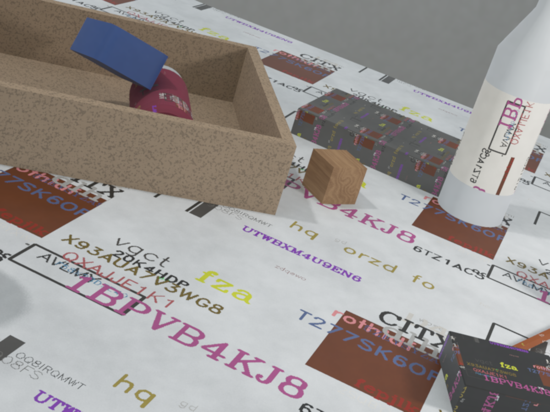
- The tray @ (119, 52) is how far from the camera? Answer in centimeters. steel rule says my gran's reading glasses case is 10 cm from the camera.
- Roughly 93.8 cm from the viewpoint.
